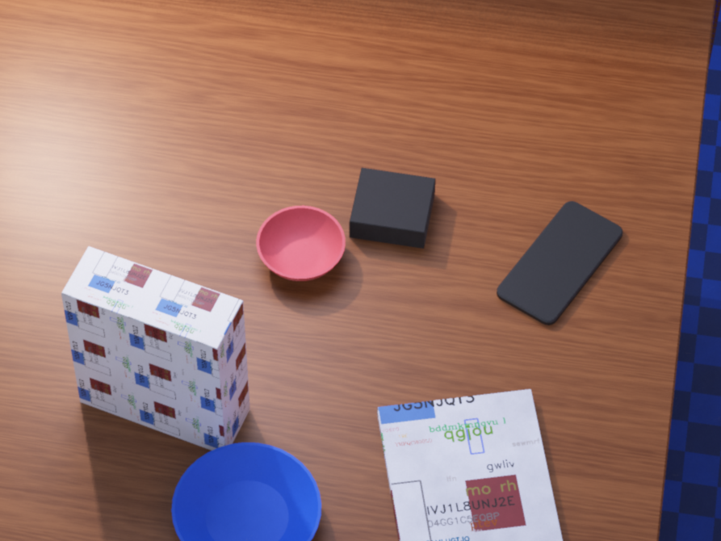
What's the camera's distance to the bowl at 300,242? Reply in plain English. It's about 2.59 meters away.
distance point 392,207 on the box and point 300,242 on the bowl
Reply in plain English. 0.1 meters or so.
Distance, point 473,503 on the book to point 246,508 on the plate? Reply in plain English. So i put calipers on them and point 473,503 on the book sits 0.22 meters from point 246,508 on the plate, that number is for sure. Straight line: 0.22 meters.
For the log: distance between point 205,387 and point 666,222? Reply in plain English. It comes to 0.56 meters.
